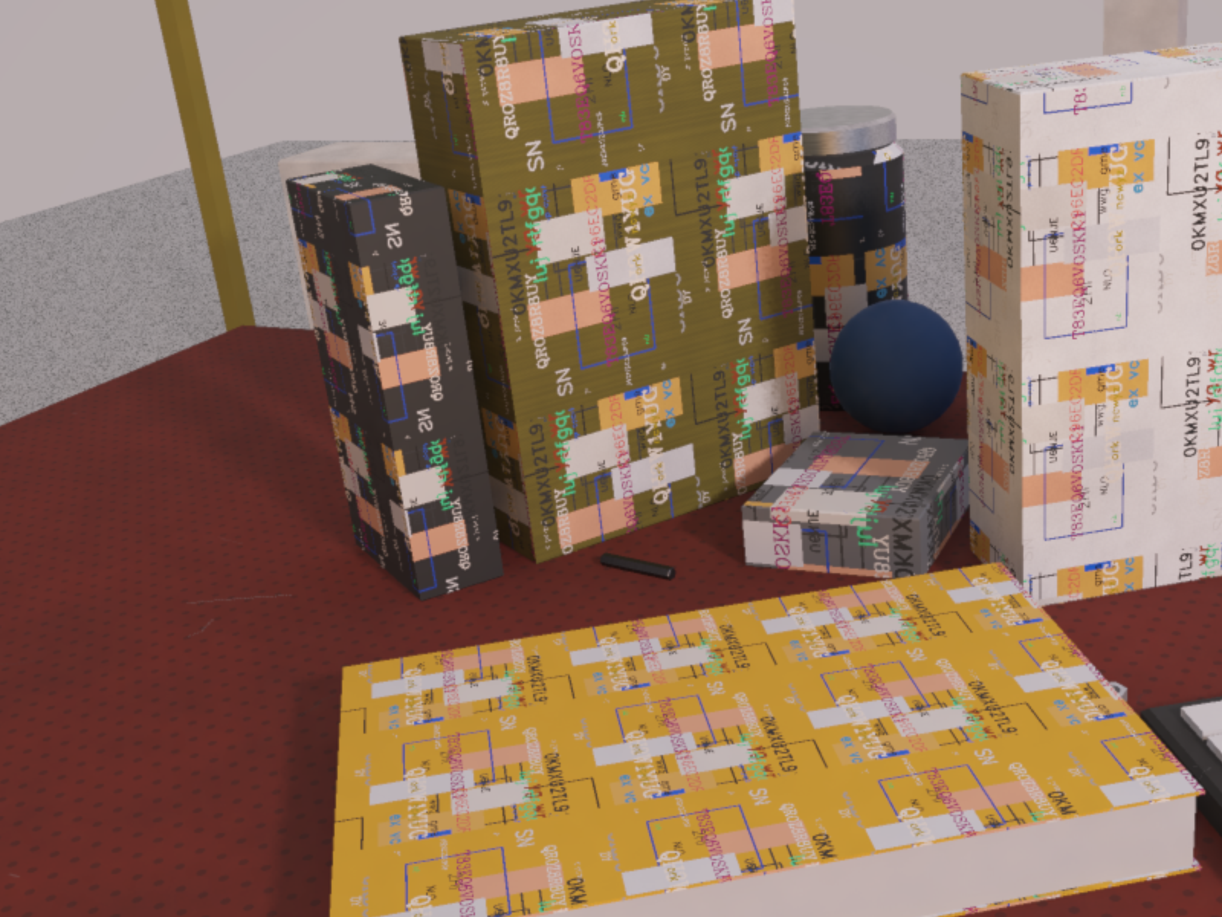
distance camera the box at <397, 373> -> 63.9 centimetres
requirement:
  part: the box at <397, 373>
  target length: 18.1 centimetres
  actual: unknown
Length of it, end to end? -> 18 centimetres
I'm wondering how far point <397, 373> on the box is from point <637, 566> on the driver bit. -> 12.8 centimetres
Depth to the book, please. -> 47.2 centimetres
